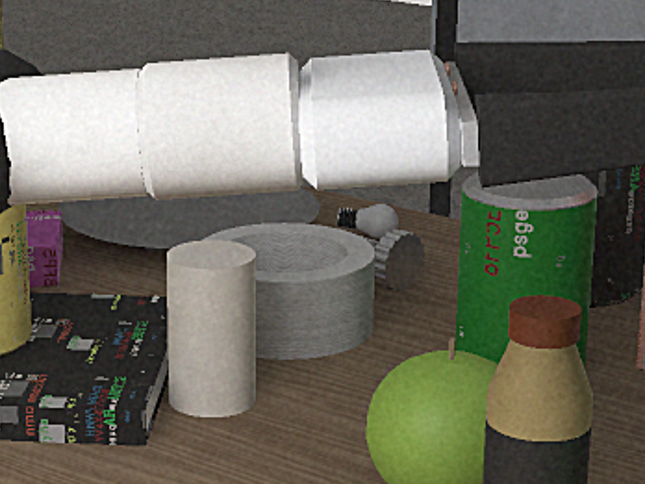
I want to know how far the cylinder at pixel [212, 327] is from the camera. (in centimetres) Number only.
97.5
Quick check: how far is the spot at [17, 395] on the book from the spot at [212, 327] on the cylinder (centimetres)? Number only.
10.9
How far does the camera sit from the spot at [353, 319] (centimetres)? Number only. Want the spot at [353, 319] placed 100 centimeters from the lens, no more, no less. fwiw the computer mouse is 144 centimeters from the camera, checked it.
108.4
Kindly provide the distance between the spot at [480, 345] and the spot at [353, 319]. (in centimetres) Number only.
8.6
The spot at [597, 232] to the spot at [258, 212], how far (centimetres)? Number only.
28
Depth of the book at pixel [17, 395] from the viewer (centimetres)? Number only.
96.3
